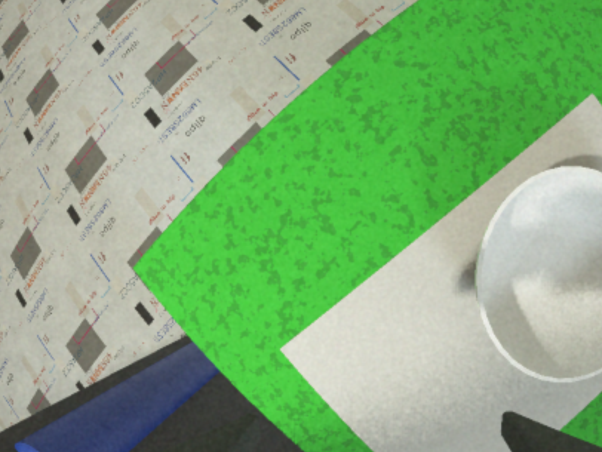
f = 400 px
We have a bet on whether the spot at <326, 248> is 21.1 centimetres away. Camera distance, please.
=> The spot at <326, 248> sits about 28.7 centimetres away.
